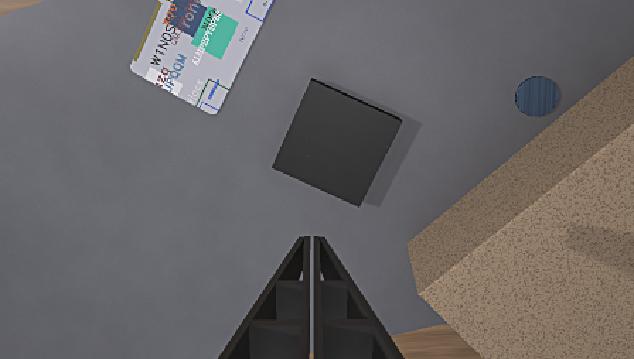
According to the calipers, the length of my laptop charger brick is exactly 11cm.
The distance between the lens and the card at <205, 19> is 24.4cm.
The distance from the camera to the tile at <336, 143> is 25.1cm.
